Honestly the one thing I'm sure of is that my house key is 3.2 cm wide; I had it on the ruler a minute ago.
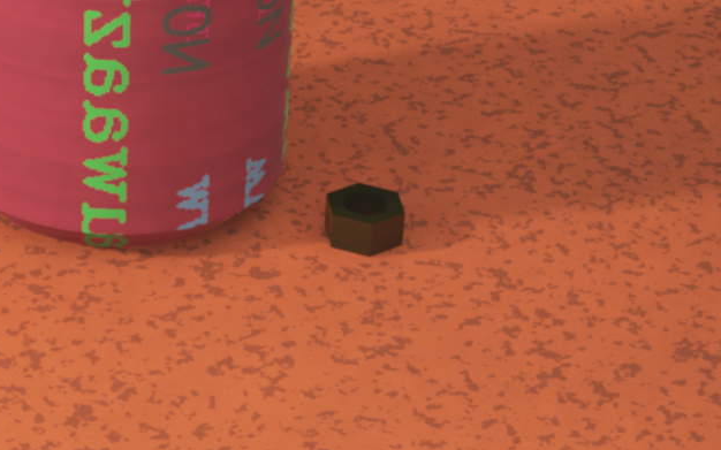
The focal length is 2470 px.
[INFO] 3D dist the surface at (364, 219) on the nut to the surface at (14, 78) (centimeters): 6.5
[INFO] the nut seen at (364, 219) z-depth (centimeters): 42.9
